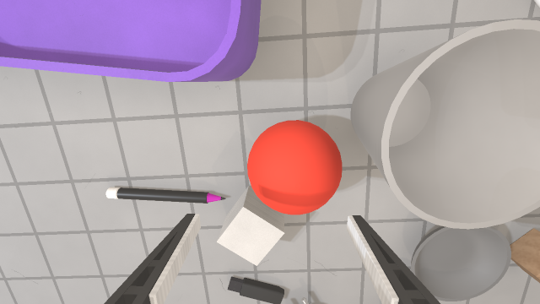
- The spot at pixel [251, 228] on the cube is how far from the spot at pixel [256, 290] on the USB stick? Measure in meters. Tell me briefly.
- Just about 0.087 m.
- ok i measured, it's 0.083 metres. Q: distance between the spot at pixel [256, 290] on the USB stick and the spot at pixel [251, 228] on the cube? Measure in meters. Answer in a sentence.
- That's given as 0.083 m.
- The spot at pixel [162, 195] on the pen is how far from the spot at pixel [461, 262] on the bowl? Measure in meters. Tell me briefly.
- 0.249 m
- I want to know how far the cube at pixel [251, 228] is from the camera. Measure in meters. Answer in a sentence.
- The depth is 0.161 m.
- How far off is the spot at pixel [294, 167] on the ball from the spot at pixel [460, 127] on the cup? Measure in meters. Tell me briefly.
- 0.105 m
